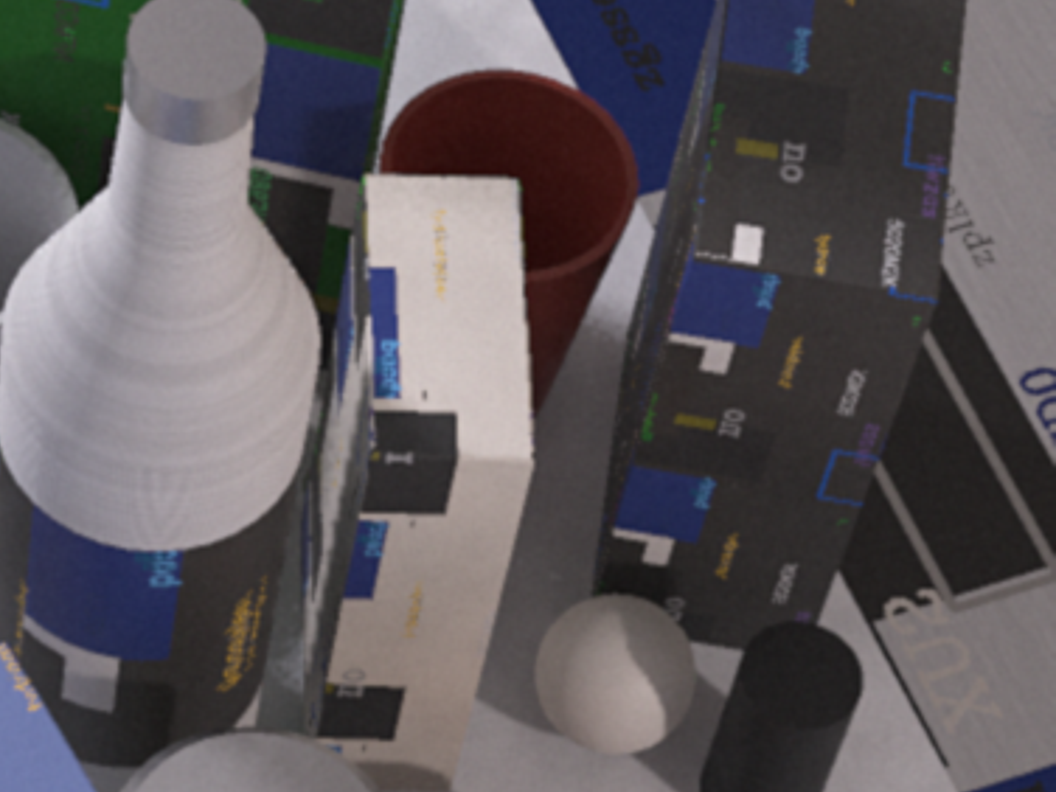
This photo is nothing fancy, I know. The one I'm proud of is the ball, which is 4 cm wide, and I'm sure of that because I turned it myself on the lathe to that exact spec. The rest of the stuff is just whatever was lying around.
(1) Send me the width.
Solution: 4 cm
